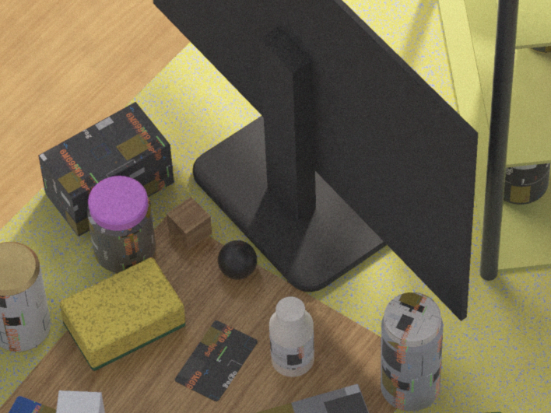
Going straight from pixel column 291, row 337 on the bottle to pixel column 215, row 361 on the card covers 0.11 m.
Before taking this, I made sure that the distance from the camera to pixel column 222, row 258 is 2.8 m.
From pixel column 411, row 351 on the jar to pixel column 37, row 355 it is 0.42 m.
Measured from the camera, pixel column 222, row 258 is 2.8 m away.
